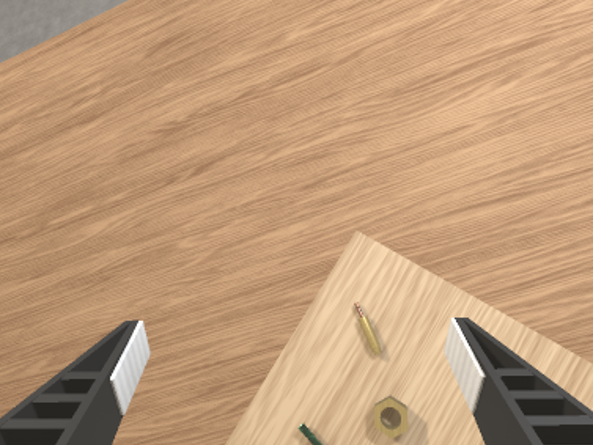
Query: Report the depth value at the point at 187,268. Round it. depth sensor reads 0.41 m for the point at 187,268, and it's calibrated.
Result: 0.41 m
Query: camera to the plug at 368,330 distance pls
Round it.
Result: 0.34 m
